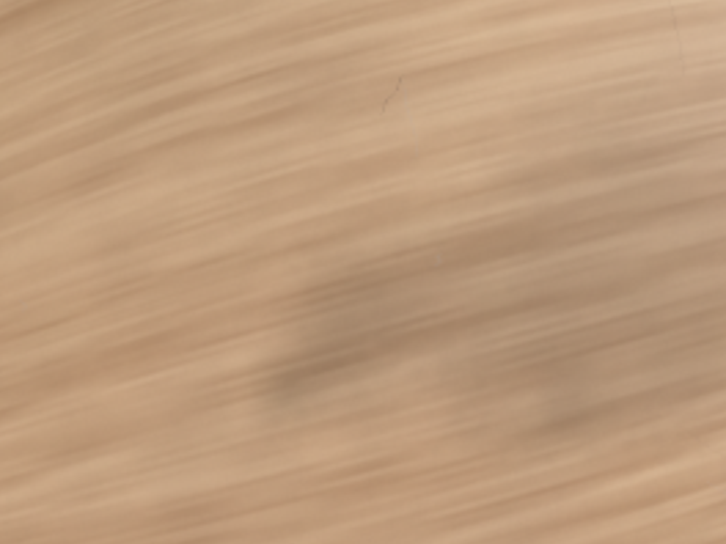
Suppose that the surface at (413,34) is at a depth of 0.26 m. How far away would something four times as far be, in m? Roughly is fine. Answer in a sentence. It works out to 1.04 m.
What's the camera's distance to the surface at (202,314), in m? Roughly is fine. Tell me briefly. 0.25 m from the camera.
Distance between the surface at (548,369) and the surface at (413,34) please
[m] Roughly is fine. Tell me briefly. Straight line: 0.12 m.
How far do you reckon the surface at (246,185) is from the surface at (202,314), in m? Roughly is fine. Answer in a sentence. It comes to 0.04 m.
